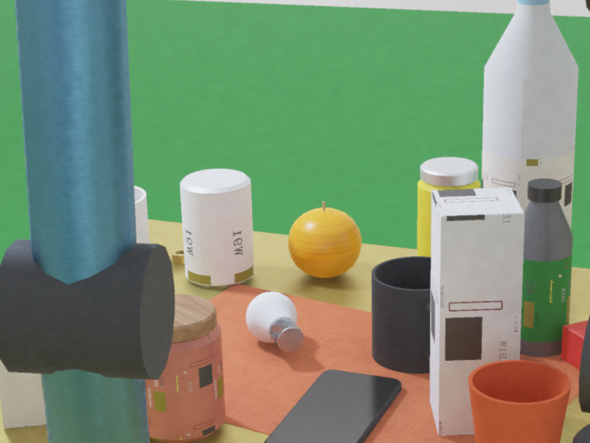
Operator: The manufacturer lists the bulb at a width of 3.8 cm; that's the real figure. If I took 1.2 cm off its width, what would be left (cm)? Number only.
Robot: 2.6
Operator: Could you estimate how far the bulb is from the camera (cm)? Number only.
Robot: 109.6
